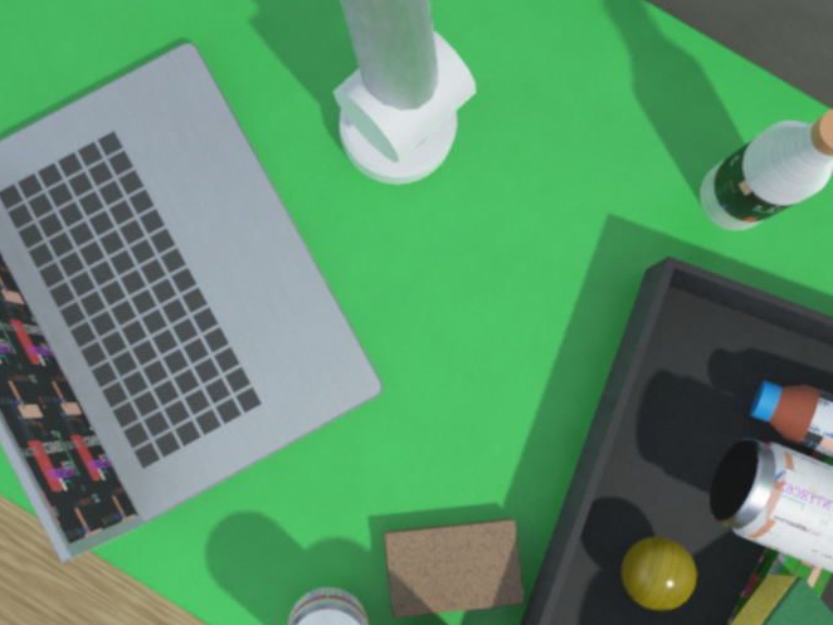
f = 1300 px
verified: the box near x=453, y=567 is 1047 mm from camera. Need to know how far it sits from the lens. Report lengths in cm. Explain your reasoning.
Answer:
Depth ~ 104.7 cm (given)
So the depth is 104.7 cm.
